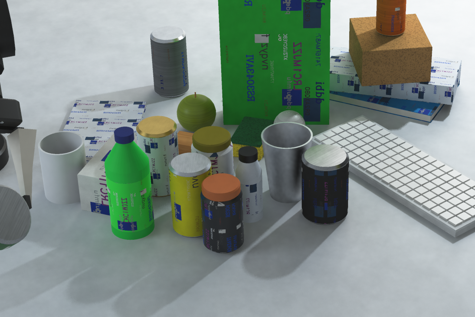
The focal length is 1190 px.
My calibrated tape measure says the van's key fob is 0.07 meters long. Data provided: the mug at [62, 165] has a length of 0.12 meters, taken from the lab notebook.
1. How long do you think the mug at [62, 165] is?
From what you told me, 0.12 meters.
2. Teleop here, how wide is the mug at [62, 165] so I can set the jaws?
0.07 meters wide.
